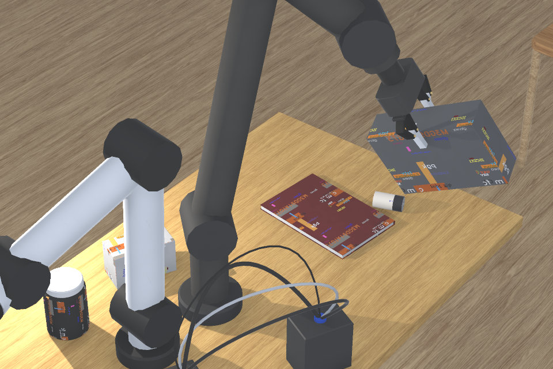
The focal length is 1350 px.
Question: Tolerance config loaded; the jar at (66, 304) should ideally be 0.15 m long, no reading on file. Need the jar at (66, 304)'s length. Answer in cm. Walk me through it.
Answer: Depth ≈ 242.5 cm
Edges: (62, 267), (69, 340)
Size in the image = √((69 − 62)² + (340 − 267)²) = 73 px
Actual size = depth × size in the image ÷ focal length = 242.5 × 73 ÷ 1350 = 13.1 cm
